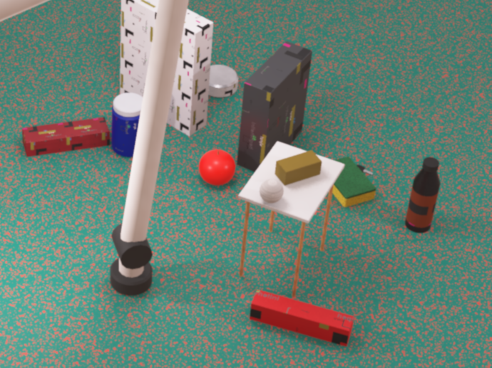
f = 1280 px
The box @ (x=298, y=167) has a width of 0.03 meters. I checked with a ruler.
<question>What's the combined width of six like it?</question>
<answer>0.18 meters</answer>
